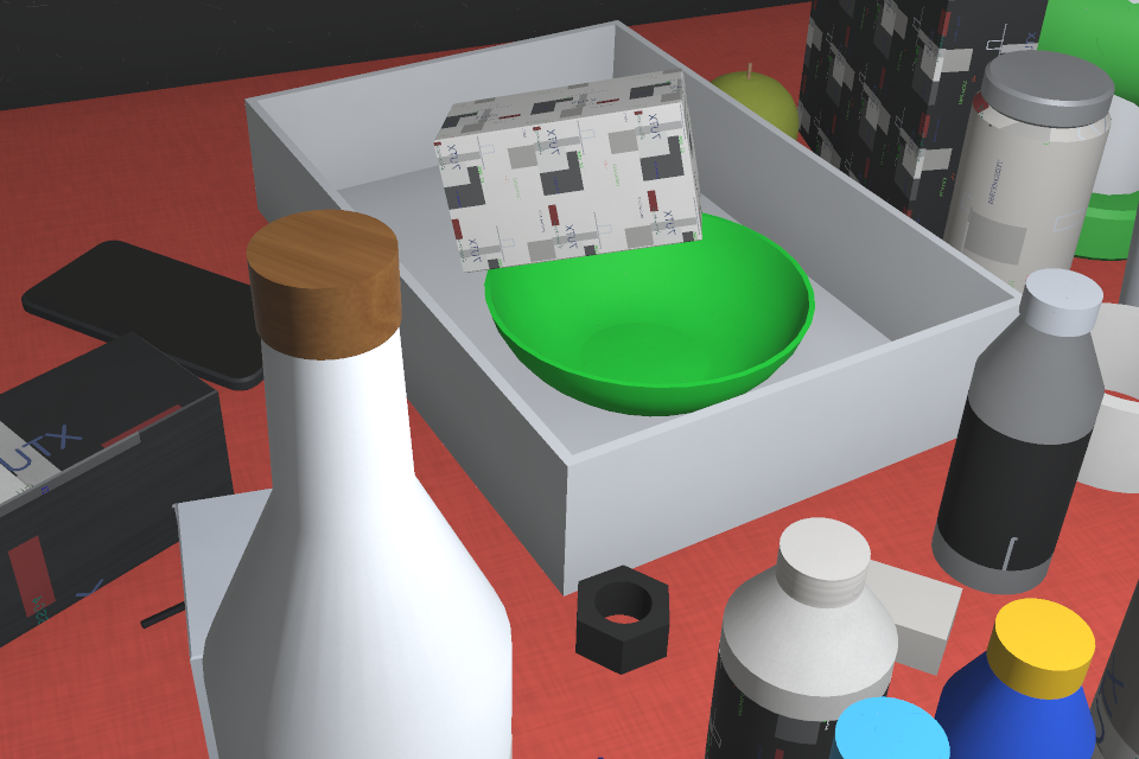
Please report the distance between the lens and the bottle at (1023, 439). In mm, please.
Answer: 580 millimetres
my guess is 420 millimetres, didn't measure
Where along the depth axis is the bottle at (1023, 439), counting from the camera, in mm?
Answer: 580 millimetres
